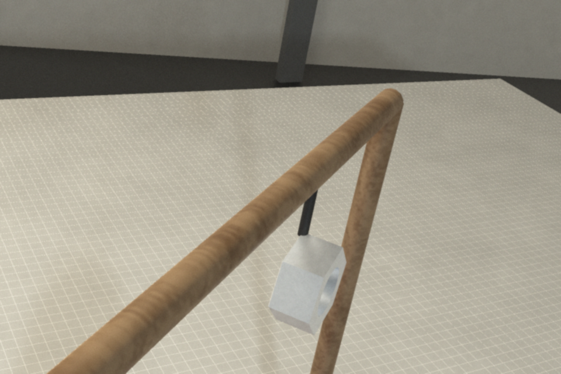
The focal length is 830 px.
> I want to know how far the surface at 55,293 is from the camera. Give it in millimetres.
532 mm.
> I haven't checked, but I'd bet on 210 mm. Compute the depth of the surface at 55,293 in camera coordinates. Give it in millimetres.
532 mm.
